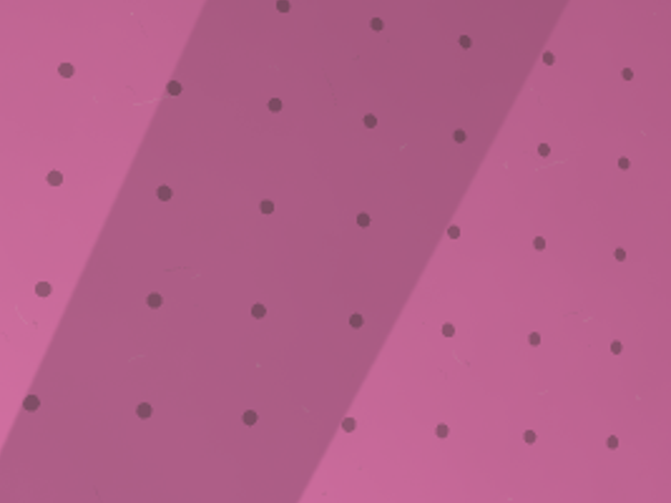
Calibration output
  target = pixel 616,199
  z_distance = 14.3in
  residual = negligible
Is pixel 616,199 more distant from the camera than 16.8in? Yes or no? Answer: No
